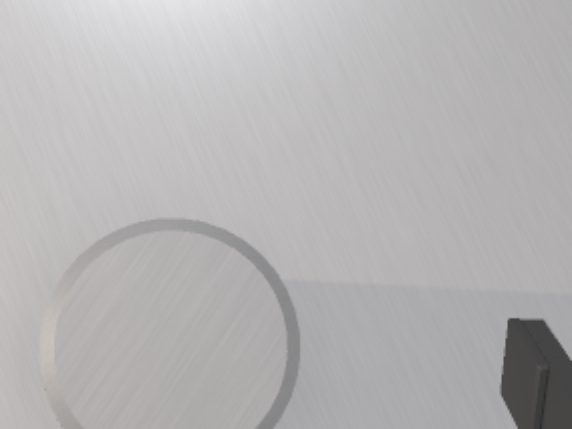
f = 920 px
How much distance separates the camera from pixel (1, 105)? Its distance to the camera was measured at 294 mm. That's 294 mm.
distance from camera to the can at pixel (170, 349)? 189 mm from the camera.
